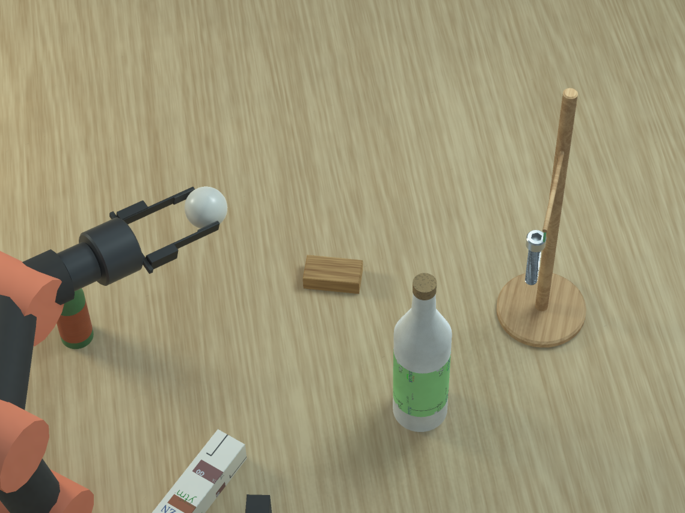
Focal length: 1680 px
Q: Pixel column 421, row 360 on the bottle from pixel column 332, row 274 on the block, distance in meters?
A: 0.32 meters
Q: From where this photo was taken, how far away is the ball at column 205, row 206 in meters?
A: 2.19 meters
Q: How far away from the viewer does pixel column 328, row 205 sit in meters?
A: 2.55 meters
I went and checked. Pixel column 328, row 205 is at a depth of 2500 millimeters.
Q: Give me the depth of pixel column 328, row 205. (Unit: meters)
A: 2.5 meters
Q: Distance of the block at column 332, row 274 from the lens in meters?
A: 2.39 meters
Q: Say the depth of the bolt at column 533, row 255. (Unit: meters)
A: 2.06 meters
